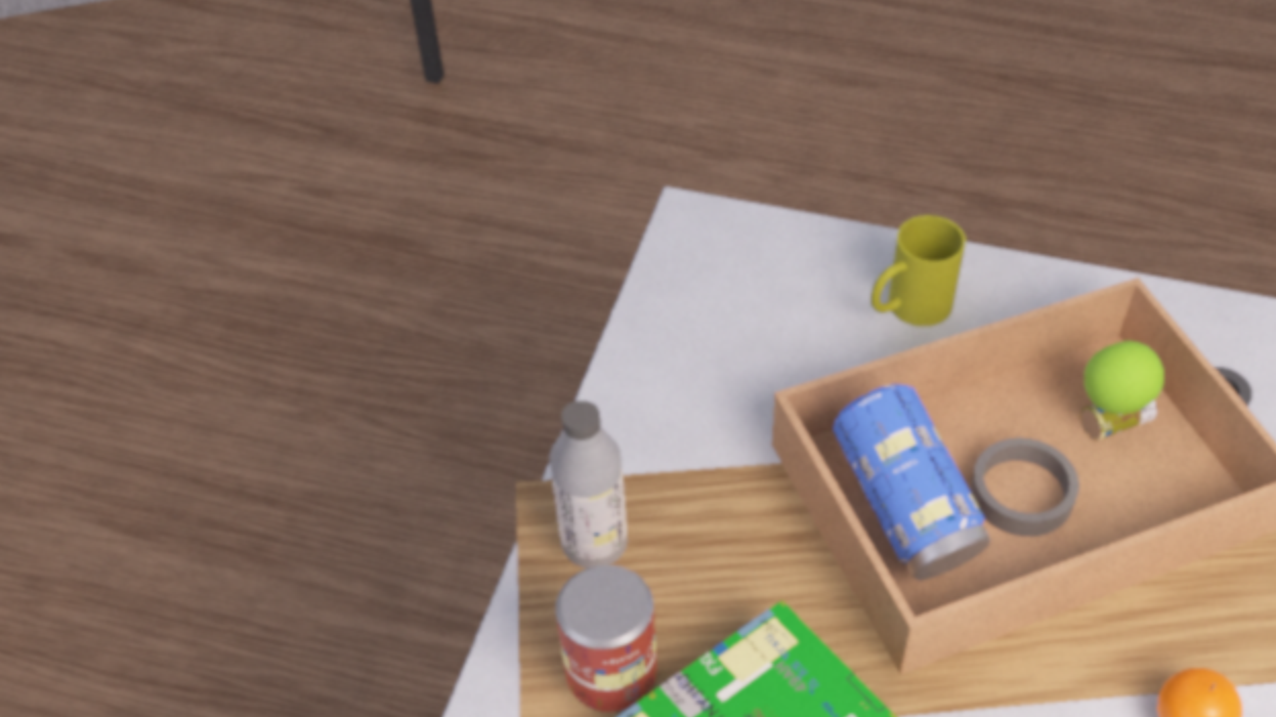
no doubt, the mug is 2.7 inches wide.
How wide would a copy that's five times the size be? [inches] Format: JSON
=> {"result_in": 13.5}
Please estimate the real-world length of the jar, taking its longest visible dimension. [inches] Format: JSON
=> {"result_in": 6.3}
